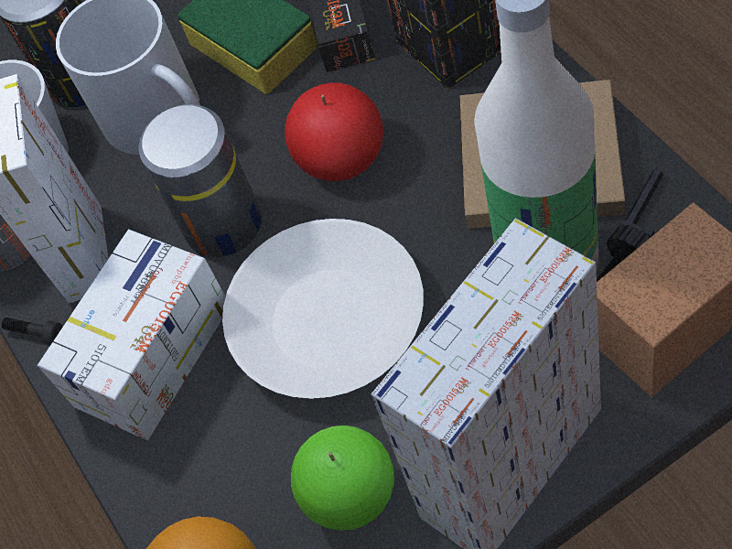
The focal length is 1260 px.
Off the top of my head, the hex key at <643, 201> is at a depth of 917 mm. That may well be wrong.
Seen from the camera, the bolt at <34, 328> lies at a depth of 1001 mm.
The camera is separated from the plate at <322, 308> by 976 mm.
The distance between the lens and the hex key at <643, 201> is 970 mm.
